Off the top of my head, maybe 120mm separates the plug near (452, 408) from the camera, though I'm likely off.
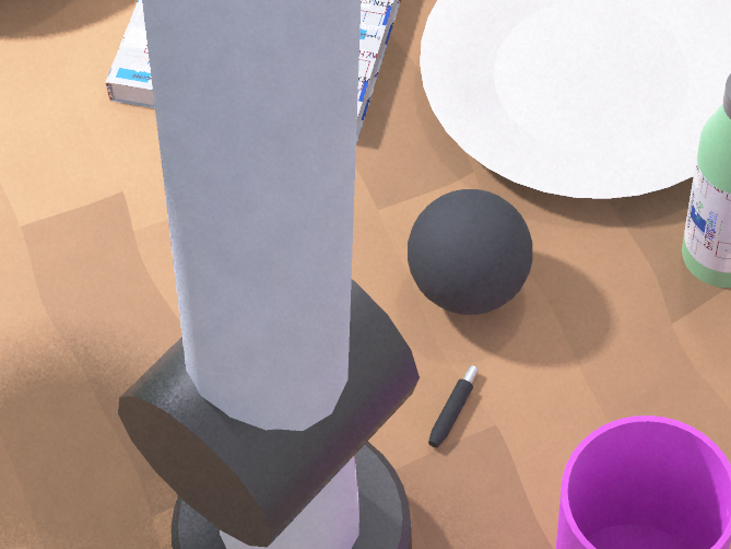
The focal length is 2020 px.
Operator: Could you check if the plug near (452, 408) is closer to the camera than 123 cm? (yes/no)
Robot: Yes
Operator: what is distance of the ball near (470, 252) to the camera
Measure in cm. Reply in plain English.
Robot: Maybe 103.6 cm.
